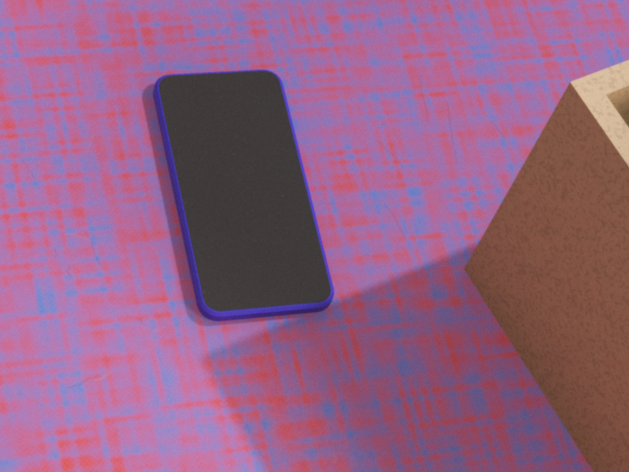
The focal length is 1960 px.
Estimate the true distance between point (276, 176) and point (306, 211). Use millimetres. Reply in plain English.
Measured in 3D, the distance from point (276, 176) to point (306, 211) is 25 millimetres.

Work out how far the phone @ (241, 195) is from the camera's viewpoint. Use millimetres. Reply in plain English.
Along the camera's viewing axis, the phone @ (241, 195) is 998 millimetres out.

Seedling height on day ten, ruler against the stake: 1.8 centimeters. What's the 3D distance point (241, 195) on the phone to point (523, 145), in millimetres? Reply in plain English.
From point (241, 195) on the phone to point (523, 145) it is 167 millimetres.

